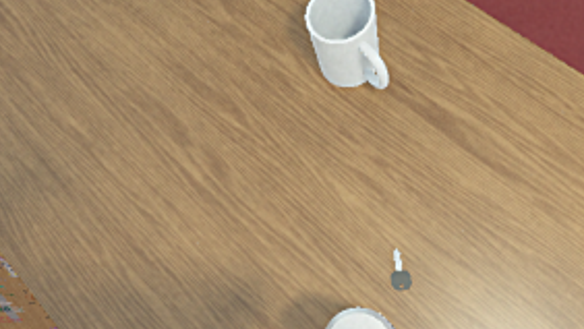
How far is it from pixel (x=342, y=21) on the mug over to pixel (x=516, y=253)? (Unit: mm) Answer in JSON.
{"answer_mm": 298}
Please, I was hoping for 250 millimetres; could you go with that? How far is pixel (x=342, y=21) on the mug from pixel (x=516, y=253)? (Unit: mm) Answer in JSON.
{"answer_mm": 298}
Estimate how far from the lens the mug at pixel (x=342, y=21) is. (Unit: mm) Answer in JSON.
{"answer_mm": 549}
